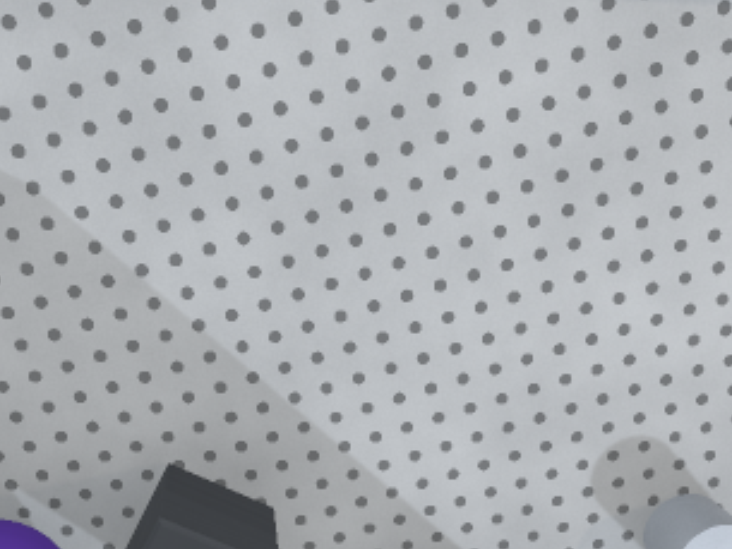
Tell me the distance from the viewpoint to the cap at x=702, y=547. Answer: approx. 24.4 cm
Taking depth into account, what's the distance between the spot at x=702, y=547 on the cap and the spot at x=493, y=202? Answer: approx. 12.5 cm
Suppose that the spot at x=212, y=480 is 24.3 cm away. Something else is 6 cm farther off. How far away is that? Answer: 30.3 cm
